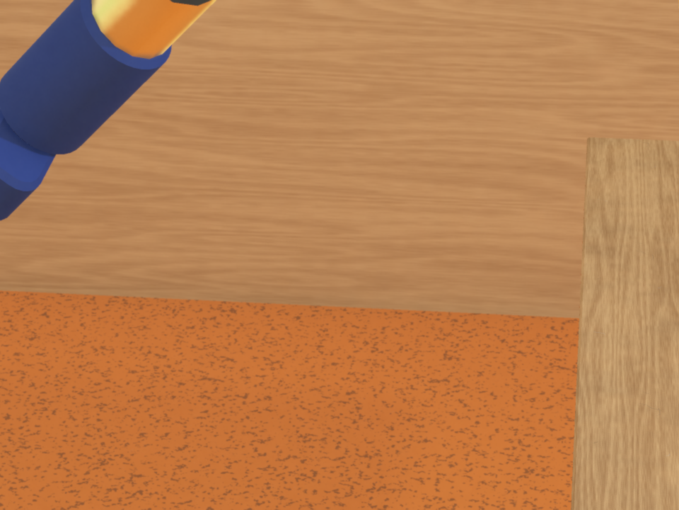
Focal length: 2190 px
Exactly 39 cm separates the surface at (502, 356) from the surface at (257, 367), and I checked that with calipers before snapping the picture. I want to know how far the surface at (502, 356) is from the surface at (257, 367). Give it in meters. 0.39m
